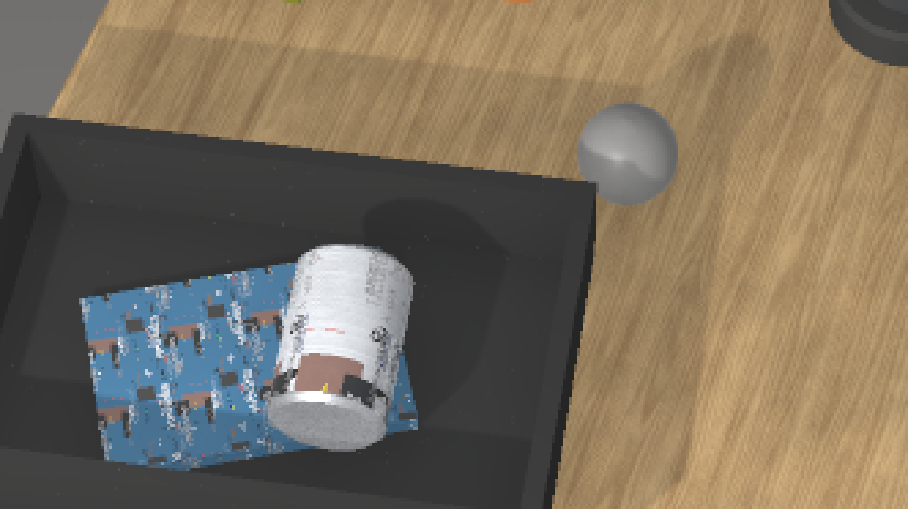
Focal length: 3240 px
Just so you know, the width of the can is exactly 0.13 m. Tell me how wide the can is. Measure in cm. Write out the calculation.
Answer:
Real span ≈ 13.0 cm (given)
No estimate is needed, so the answer is 13.0 cm.
